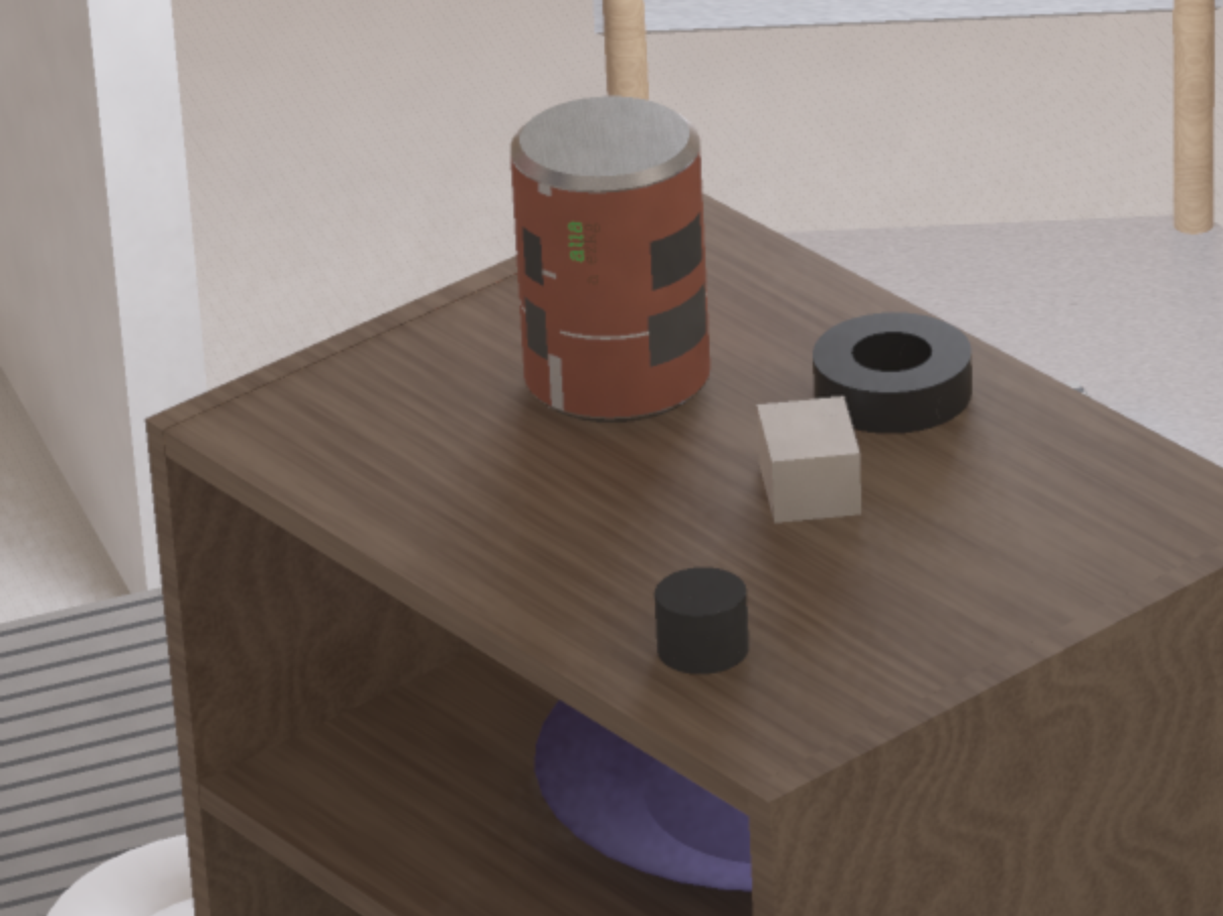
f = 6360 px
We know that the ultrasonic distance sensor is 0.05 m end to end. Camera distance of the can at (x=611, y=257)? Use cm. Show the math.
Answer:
Actual size ≈ 12.7 cm
Opposite edges: (602, 97), (617, 422)
Size in pixels = √((617 - 602)² + (422 - 97)²) = 325 px
Depth = focal length · actual size / size in pixels = 6360 · 12.7 / 325 = 248.5 cm
